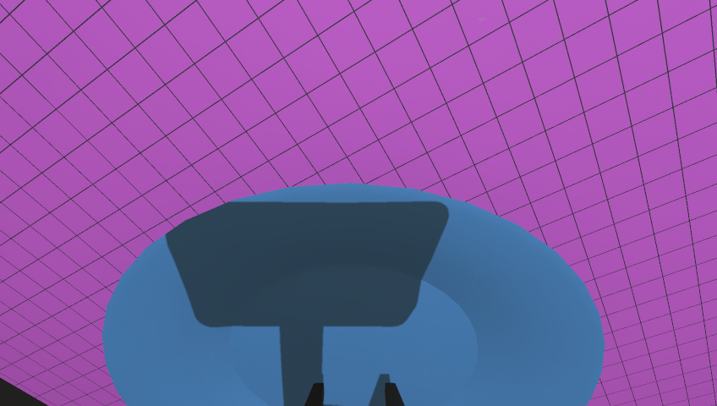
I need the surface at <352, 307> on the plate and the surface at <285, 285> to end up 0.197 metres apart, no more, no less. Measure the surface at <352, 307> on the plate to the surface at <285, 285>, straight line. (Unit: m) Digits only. 0.026
